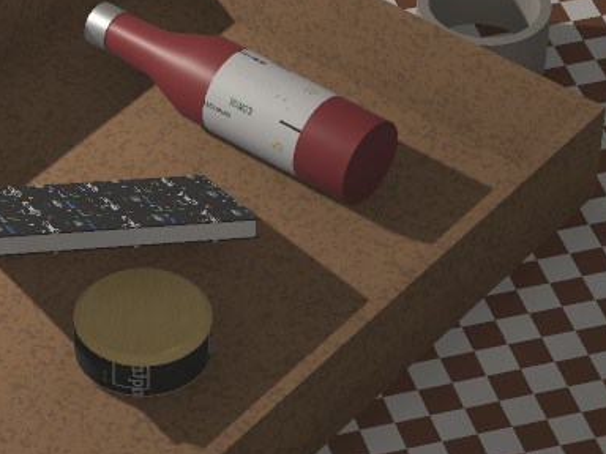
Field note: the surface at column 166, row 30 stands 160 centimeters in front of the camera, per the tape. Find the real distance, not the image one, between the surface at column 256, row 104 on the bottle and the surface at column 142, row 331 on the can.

I get 16 centimeters.

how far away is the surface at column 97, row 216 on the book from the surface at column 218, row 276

Straight line: 8 centimeters.

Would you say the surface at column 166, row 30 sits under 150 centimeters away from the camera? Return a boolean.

False

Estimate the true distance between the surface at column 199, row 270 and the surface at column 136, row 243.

I get 7 centimeters.

